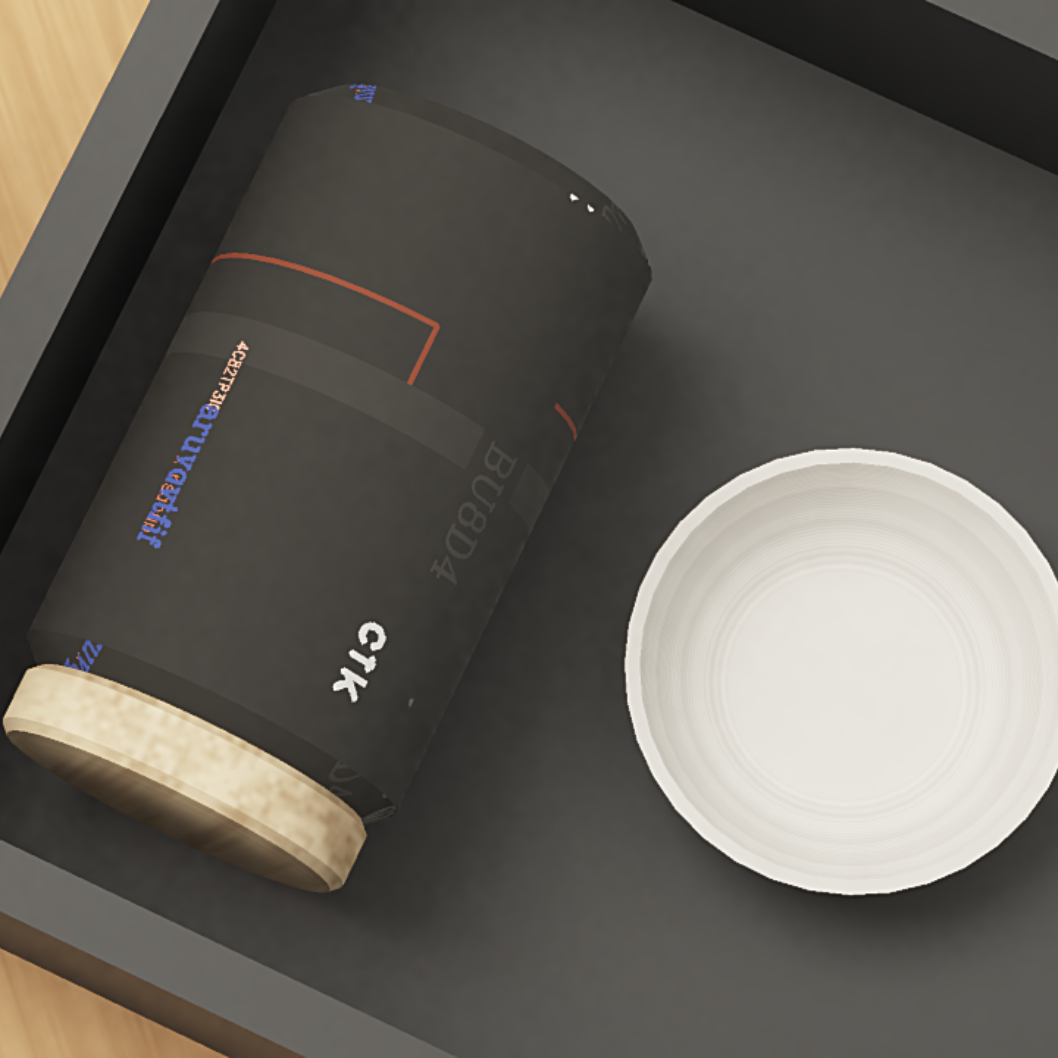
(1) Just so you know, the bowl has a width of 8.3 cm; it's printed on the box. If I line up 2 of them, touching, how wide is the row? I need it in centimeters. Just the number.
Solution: 16.6
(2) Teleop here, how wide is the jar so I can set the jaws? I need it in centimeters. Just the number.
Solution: 7.3
